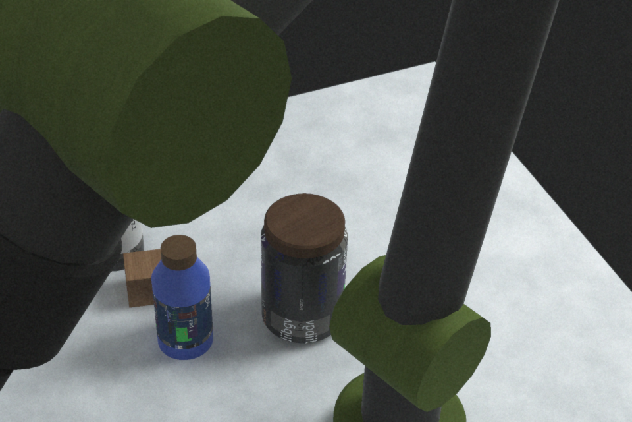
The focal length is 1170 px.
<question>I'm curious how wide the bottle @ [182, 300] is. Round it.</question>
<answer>Around 5 centimetres</answer>
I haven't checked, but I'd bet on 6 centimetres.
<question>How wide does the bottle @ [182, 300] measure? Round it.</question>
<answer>Around 5 centimetres</answer>
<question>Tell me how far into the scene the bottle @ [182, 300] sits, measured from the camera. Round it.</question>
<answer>Around 99 centimetres</answer>
